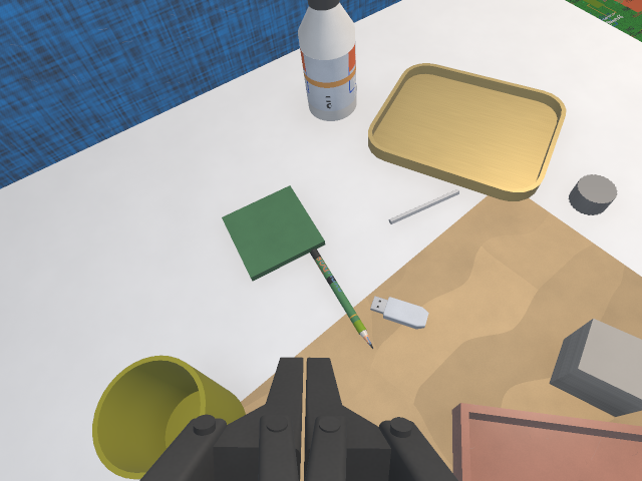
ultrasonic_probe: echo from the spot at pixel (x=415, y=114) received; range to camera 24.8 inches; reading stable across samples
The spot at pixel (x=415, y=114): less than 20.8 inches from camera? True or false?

False.

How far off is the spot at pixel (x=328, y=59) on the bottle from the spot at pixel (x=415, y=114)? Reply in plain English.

Straight line: 6.4 inches.

